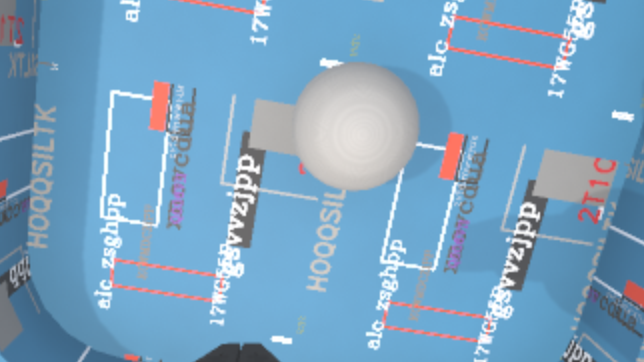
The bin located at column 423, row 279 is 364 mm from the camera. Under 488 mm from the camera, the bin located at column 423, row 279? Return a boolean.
True
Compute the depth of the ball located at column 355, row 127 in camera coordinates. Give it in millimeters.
279 mm
